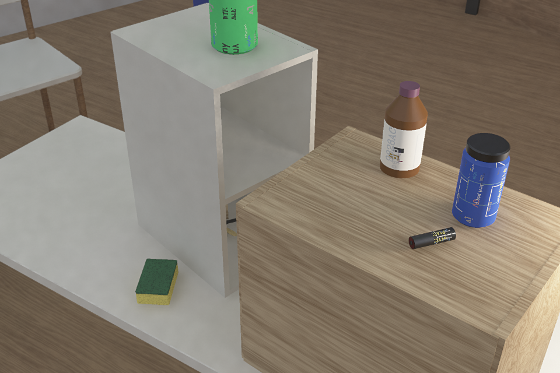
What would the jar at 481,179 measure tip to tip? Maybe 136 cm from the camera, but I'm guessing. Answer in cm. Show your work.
Depth ≈ 96.5 cm
Opposite edges: (470, 226), (491, 133)
Span in the image = √((491 − 470)² + (226 − 133)²) = 95 px
Focal length ≈ 680 px
Real span = depth × span in the image / focal length = 96.5 × 95 / 680 = 13.5 cm
